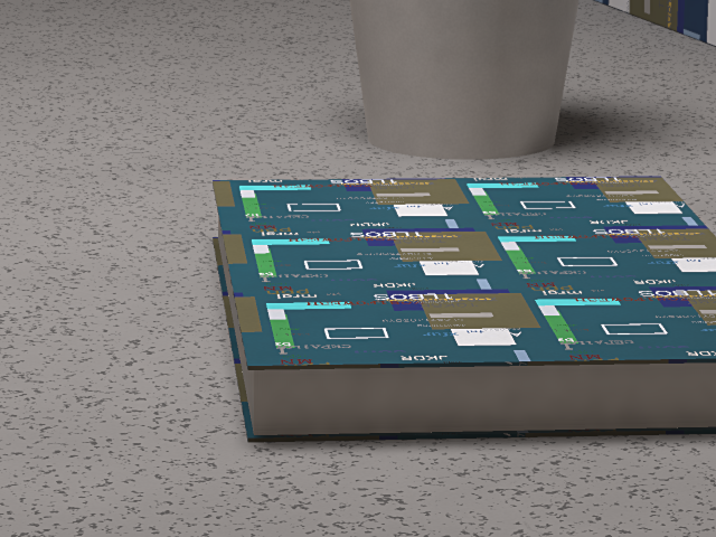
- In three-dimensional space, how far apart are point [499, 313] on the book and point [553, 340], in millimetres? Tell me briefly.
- About 26 millimeters, straight-line.
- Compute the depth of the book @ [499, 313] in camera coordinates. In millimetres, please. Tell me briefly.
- Maybe 670 millimeters.
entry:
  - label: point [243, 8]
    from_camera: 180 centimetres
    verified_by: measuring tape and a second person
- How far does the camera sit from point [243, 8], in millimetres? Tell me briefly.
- The depth is 1800 millimeters.
